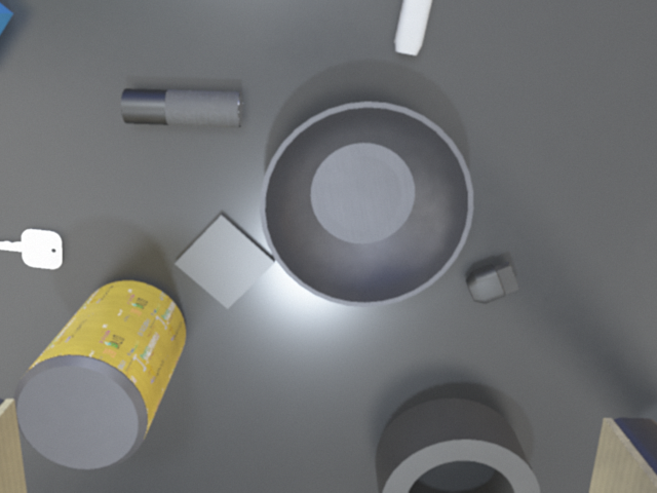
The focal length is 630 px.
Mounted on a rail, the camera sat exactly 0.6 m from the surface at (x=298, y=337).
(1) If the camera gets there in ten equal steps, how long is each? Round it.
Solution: That would be 0.06 m.
